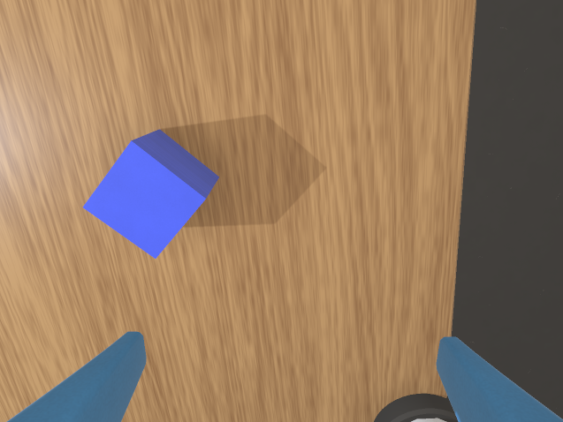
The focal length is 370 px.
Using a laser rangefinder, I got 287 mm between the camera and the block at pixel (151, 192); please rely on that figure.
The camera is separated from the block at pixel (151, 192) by 287 mm.
